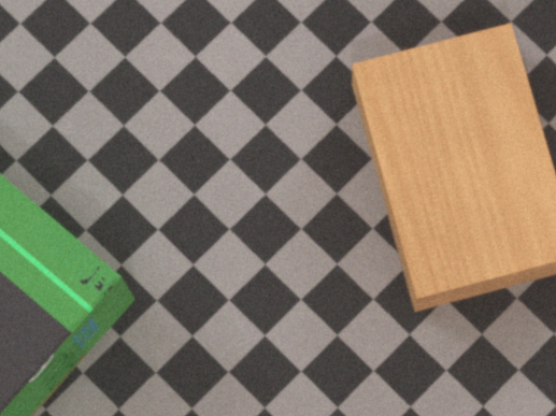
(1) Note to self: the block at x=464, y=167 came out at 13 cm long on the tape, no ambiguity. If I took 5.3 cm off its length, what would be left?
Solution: 7.7 cm
